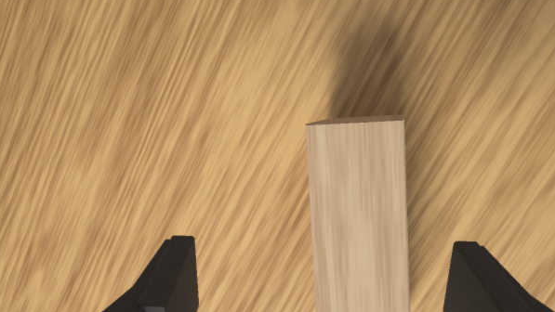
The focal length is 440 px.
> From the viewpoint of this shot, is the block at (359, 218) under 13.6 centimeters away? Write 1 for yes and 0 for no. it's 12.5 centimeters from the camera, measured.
1
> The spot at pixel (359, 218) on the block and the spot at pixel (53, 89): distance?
15.4 centimeters
